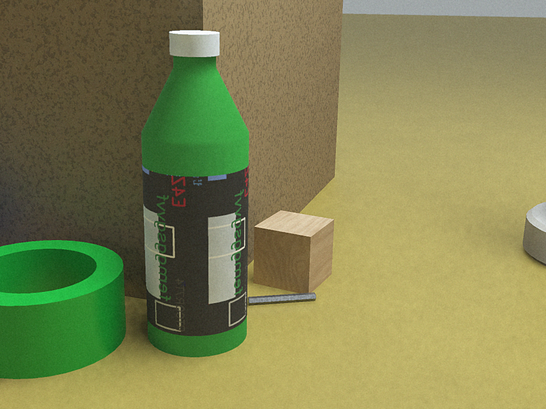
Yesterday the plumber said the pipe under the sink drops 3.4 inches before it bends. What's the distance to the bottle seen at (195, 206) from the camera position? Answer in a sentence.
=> The z-distance from the camera to the bottle seen at (195, 206) is 17.2 inches.
